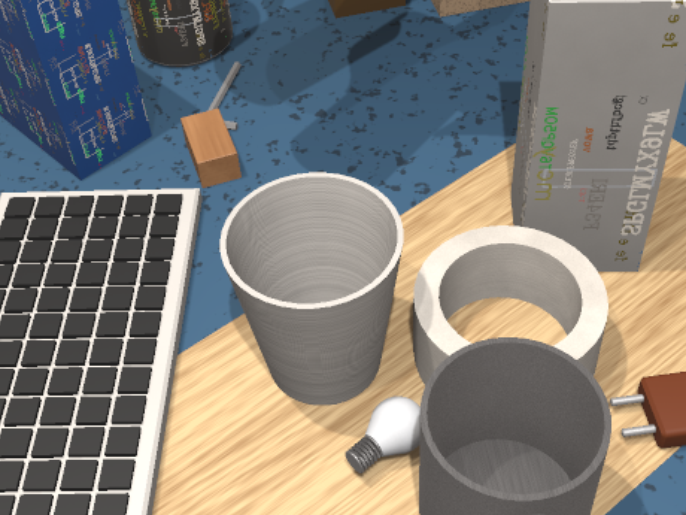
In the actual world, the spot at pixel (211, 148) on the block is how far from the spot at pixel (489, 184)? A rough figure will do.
7 inches
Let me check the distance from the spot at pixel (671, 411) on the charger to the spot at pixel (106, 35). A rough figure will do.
16 inches
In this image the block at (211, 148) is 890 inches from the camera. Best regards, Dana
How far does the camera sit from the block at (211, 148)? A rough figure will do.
That 890 inches doesn't fit this picture. I'd estimate 26 inches.
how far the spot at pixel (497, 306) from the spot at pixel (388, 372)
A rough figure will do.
3 inches
